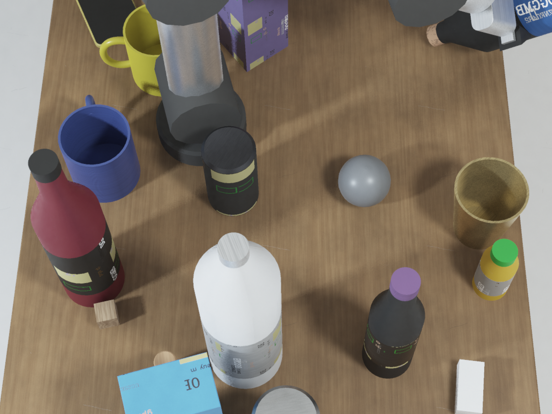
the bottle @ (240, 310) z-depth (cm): 102
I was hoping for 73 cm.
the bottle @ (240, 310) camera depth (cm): 102
